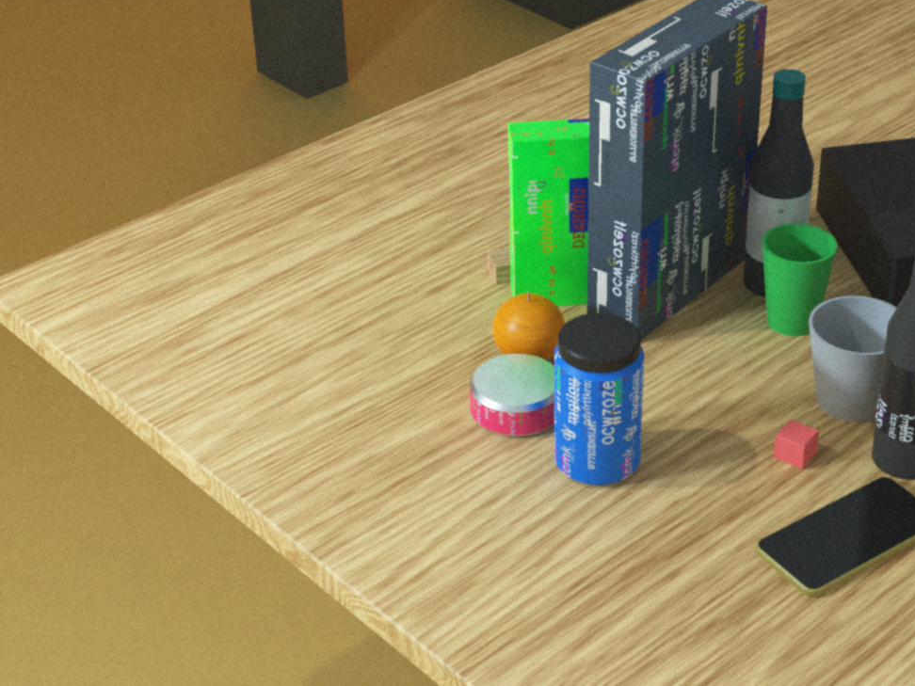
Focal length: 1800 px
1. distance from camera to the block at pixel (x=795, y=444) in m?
1.5
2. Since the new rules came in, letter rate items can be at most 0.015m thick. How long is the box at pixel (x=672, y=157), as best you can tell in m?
0.3
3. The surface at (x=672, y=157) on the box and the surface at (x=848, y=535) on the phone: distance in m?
0.4
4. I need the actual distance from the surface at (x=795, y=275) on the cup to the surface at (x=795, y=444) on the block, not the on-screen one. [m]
0.2
